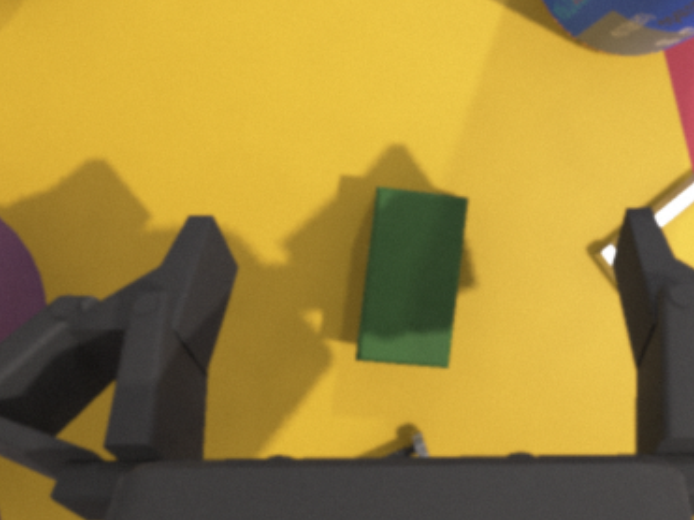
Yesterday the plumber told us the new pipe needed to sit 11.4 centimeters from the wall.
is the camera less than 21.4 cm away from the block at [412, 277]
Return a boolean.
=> True
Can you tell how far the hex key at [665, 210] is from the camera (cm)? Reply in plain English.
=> Measured from the camera, the hex key at [665, 210] is 19 cm away.
